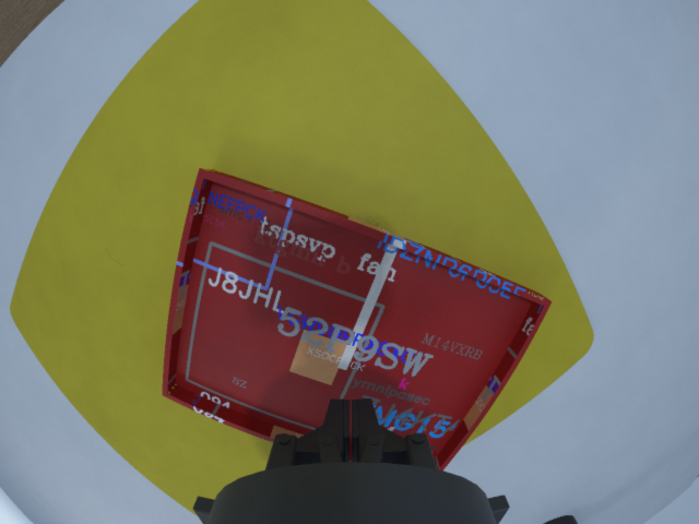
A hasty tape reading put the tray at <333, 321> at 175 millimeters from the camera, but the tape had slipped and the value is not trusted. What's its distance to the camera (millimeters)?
about 152 millimeters
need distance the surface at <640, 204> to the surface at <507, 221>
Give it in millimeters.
about 108 millimeters
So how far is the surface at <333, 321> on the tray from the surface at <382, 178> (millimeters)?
about 72 millimeters
